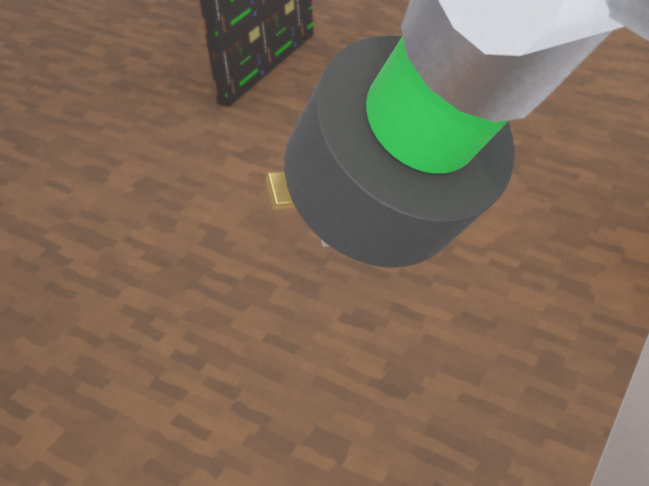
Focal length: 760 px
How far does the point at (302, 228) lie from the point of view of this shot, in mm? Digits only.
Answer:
1664
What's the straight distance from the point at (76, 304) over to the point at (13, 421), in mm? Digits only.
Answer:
273
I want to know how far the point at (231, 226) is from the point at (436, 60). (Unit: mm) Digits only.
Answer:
1473
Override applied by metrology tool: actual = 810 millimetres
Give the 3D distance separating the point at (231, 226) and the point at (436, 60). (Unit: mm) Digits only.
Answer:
810
